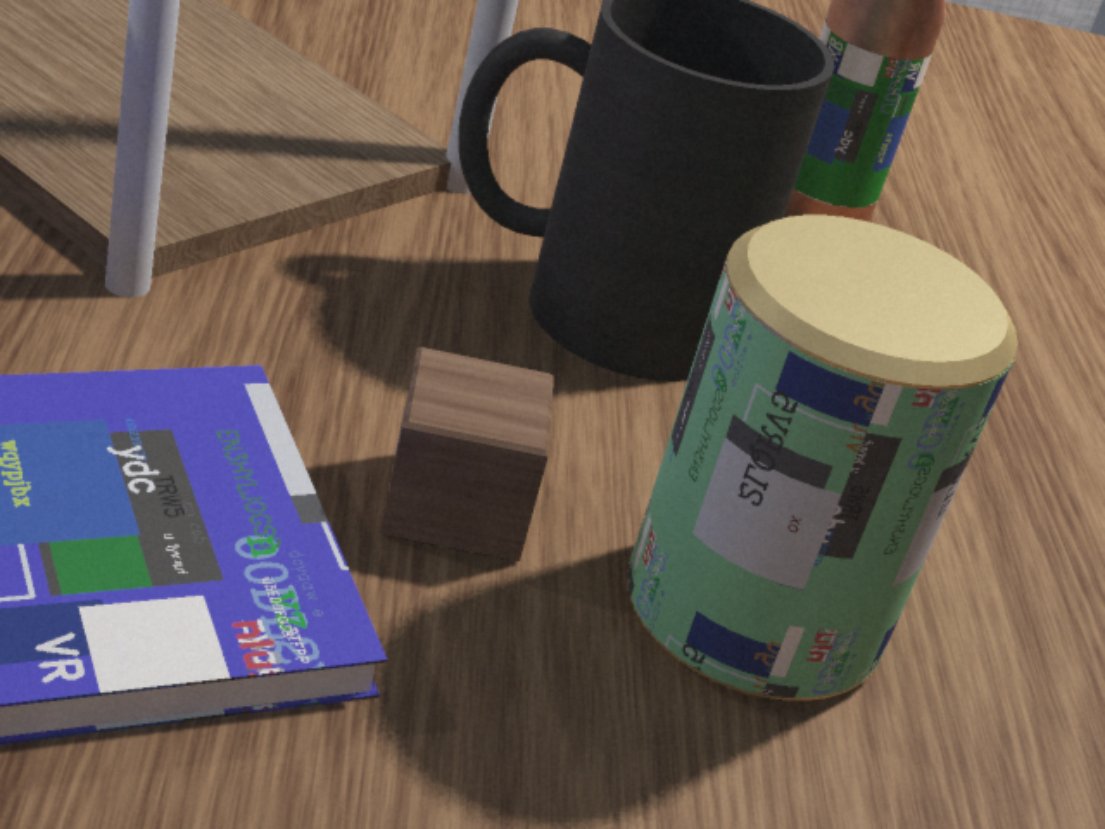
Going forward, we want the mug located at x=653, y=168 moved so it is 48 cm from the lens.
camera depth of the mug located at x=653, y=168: 53 cm
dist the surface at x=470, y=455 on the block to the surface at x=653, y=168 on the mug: 12 cm
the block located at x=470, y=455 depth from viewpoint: 46 cm
